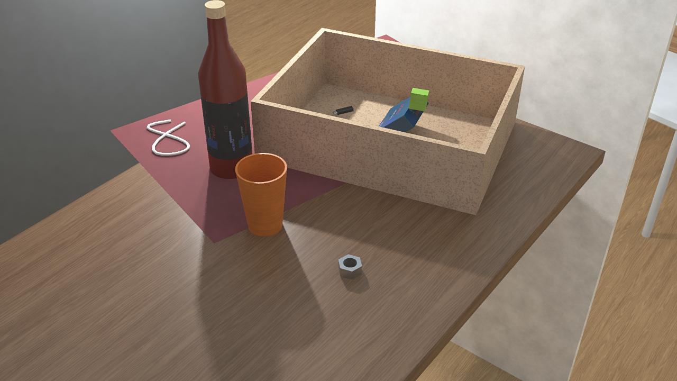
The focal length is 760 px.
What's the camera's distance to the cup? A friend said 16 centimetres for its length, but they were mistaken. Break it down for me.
Physical size ≈ 12.8 cm
Endpoints: (261, 153), (261, 236)
Size in the image = 236 − 153 = 83 px
Distance from the camera = focal length × physical size / size in the image = 760 × 12.8 / 83 = 117.2 cm
